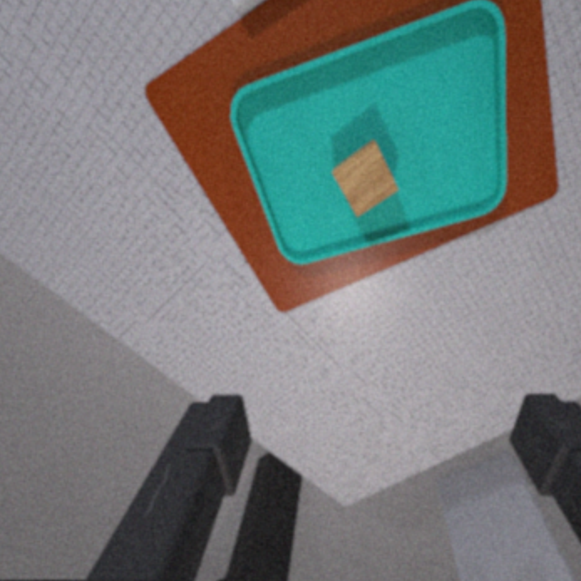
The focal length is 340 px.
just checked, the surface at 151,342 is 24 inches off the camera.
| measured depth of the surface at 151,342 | 24 inches |
